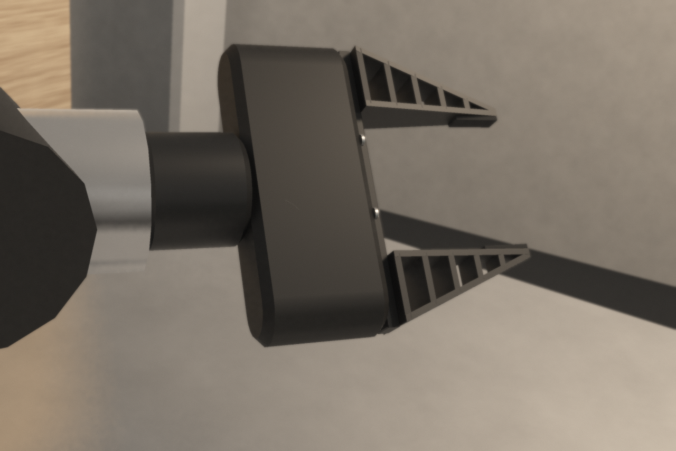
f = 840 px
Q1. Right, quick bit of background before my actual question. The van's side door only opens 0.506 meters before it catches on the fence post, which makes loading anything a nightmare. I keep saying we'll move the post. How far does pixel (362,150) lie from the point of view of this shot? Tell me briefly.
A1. Approximately 0.368 meters.

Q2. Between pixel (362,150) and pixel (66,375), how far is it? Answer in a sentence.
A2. I'd say 0.307 meters.

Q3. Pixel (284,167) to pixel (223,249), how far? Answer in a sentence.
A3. It comes to 0.427 meters.

